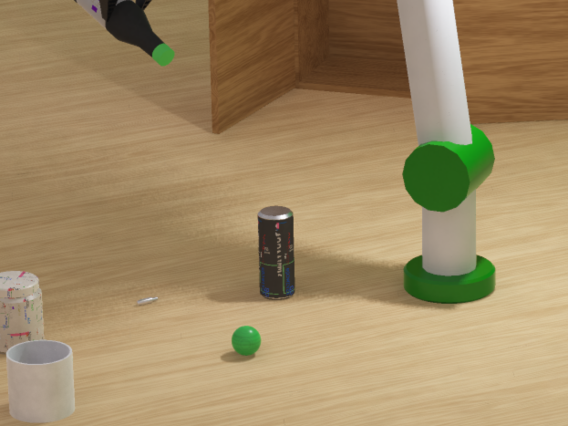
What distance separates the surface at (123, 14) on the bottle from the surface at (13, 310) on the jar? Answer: 0.54m
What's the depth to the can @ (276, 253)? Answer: 4.51m
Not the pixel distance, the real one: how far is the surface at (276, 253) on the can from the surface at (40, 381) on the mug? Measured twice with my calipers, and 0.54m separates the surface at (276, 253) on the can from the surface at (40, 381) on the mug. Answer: 0.54m
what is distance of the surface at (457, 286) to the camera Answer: 4.47m
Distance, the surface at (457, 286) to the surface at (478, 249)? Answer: 0.24m
